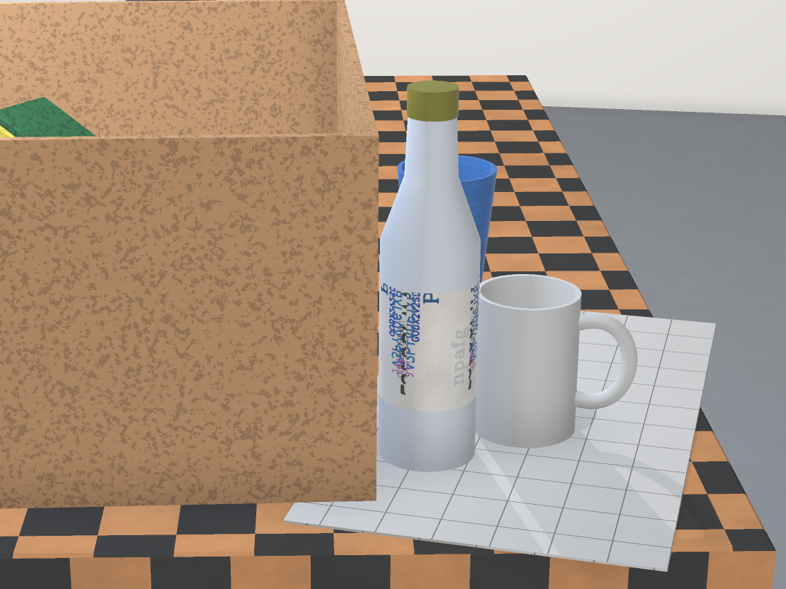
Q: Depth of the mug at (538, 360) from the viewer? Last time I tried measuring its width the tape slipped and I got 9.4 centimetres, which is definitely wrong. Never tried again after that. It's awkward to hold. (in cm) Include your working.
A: Actual size ≈ 9.9 cm
Edge pixels: (477, 359), (636, 364)
Size in pixels = √((636 − 477)² + (364 − 359)²) = 159 px
Focal length ≈ 1750 px
Depth = focal length × actual size / size in pixels = 1750 × 9.9 / 159 = 109.0 cm
